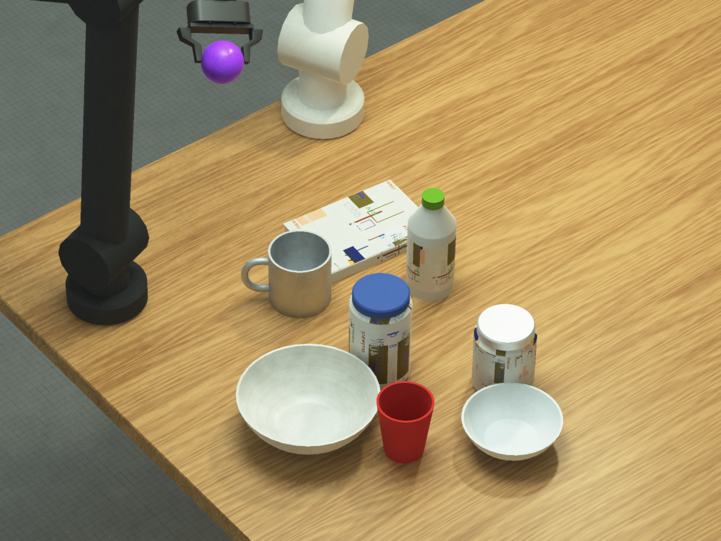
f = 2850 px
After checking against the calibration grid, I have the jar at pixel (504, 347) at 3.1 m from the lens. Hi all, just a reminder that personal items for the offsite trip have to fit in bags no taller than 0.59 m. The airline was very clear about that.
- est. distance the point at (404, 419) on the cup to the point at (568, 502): 0.2 m
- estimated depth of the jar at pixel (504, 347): 3.1 m
